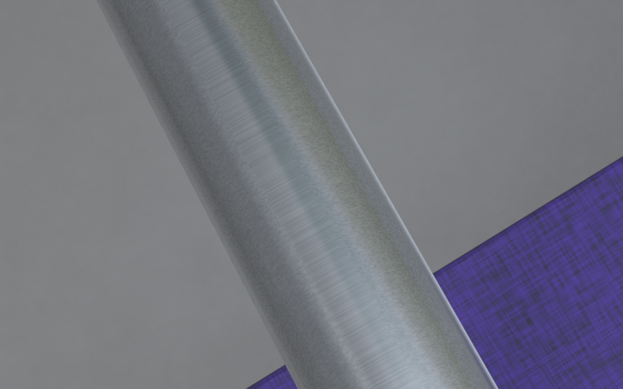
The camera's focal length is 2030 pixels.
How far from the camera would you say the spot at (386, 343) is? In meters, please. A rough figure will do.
0.48 m.
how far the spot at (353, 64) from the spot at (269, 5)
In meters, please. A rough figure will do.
1.55 m.
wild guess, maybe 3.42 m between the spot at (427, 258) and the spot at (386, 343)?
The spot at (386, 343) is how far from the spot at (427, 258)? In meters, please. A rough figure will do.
1.6 m.
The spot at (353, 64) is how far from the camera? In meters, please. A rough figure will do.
2.08 m.
